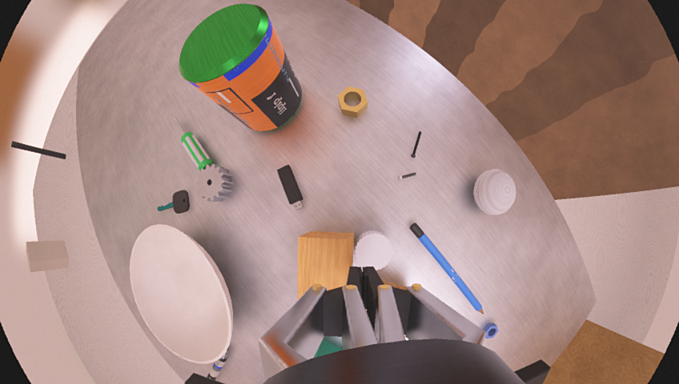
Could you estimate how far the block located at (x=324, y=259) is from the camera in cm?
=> 15.6cm
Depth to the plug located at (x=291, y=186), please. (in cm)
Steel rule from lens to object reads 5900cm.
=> That 5900cm doesn't fit this picture. I'd estimate 20.3cm.
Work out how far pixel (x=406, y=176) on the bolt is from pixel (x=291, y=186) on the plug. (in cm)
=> 10.6cm
